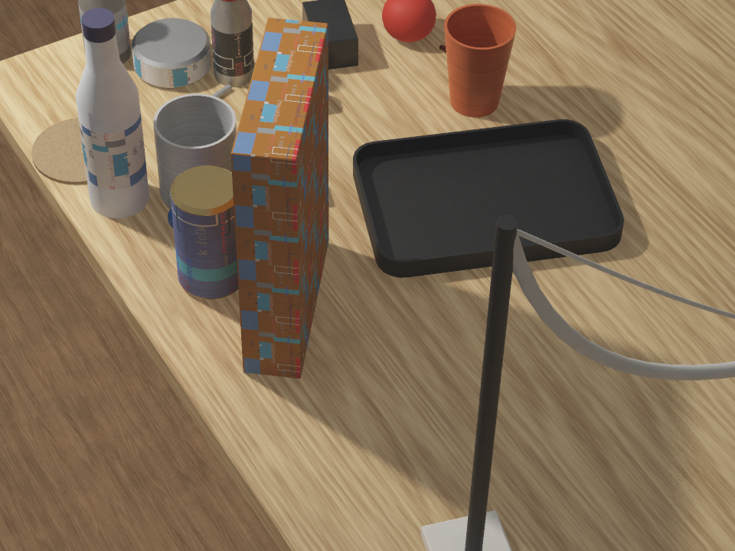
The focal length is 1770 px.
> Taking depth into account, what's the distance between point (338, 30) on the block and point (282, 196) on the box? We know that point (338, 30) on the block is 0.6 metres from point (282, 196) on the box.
I get 0.6 metres.
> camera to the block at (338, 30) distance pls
That's 2.3 metres.
